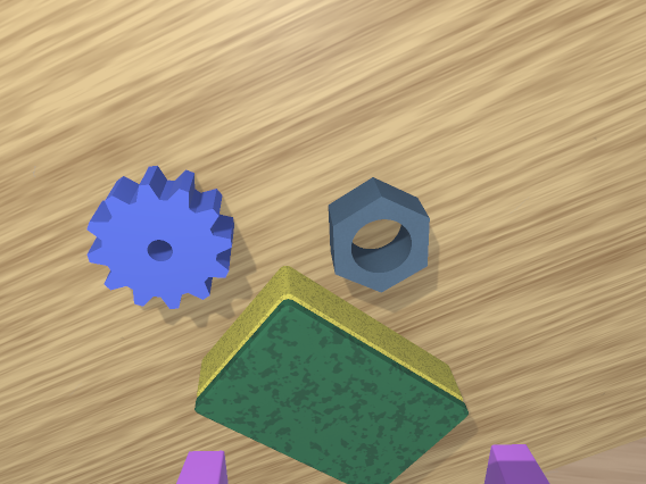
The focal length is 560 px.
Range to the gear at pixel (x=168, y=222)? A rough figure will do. The distance between the lens and the gear at pixel (x=168, y=222) is 18 cm.
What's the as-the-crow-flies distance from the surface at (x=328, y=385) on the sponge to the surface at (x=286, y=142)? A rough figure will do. The 3D distance between the surface at (x=328, y=385) on the sponge and the surface at (x=286, y=142) comes to 9 cm.
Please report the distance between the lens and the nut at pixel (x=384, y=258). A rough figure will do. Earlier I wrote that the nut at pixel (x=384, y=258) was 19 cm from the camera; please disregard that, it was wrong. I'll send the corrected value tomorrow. The camera depth at the nut at pixel (x=384, y=258) is 20 cm.
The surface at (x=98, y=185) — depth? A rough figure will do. Along the camera's viewing axis, the surface at (x=98, y=185) is 19 cm out.
